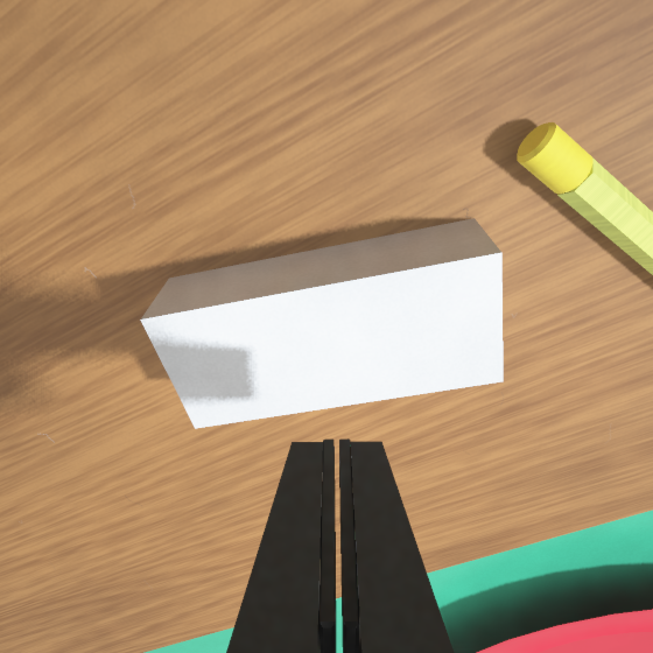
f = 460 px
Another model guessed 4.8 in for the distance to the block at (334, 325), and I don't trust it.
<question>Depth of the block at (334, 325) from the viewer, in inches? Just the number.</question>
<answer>4.2</answer>
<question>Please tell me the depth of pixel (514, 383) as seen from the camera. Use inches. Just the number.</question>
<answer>5.7</answer>
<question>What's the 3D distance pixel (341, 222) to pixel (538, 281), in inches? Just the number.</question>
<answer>2.2</answer>
